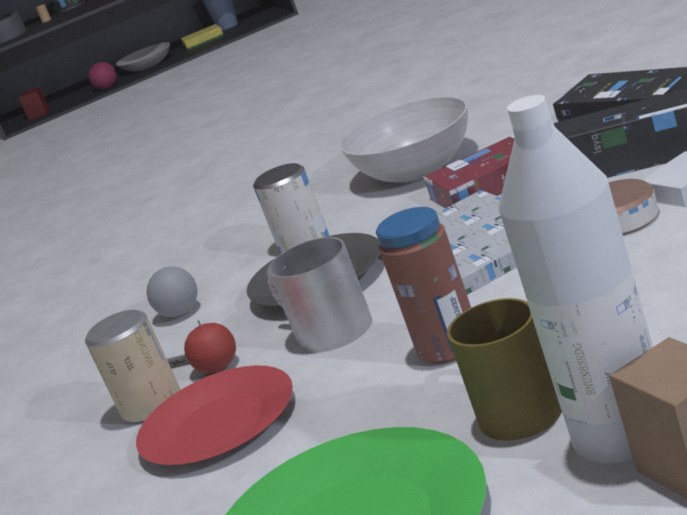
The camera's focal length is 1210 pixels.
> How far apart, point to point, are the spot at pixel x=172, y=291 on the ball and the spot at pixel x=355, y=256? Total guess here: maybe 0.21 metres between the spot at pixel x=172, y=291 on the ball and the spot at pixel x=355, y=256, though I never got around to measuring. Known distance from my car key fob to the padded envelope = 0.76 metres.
0.24 metres
